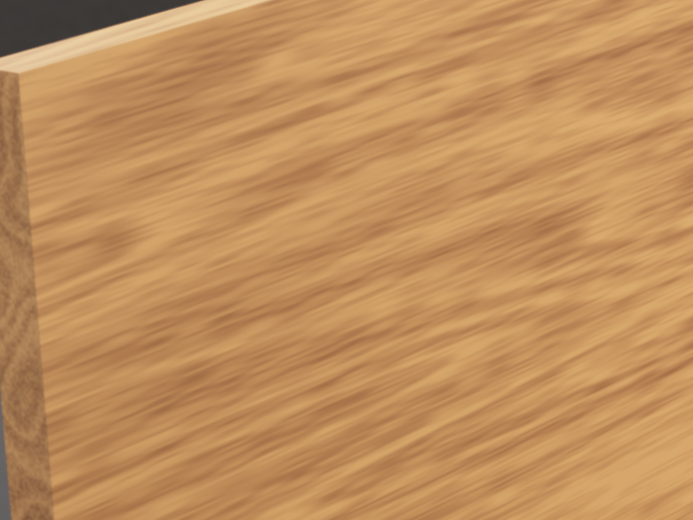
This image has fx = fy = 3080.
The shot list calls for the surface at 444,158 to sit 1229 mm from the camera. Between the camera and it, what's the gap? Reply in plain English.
The camera sees the surface at 444,158 at a depth of 1109 mm.
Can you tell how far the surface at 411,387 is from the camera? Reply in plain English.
The surface at 411,387 sits 1114 mm from the camera.
